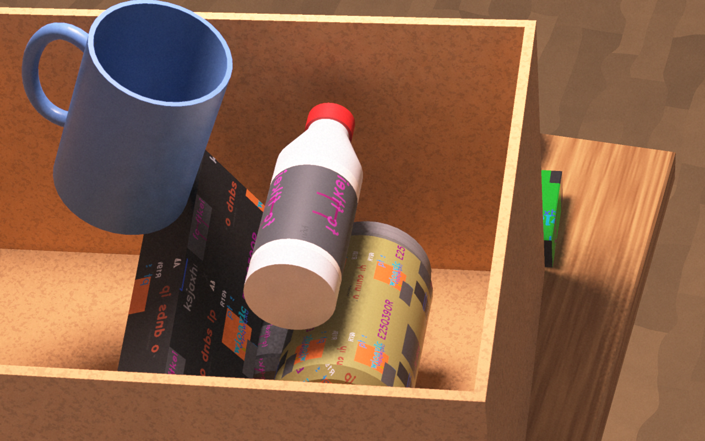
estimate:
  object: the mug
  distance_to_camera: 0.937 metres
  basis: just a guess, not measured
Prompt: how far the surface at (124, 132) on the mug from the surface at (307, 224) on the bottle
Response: approximately 0.116 metres

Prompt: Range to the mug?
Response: approximately 1.121 metres

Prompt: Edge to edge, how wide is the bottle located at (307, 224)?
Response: approximately 0.053 metres

